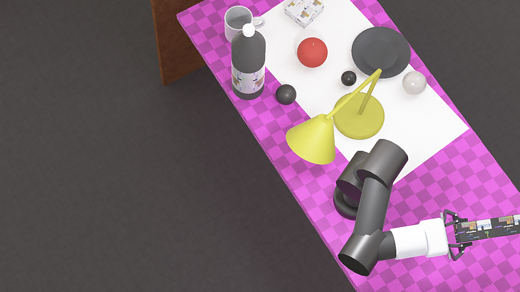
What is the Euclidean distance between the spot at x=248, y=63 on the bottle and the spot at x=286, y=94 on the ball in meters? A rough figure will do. about 0.2 m
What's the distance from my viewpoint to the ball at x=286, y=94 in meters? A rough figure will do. about 3.1 m
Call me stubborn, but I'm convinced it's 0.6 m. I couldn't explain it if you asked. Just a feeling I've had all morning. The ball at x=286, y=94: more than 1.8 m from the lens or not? yes
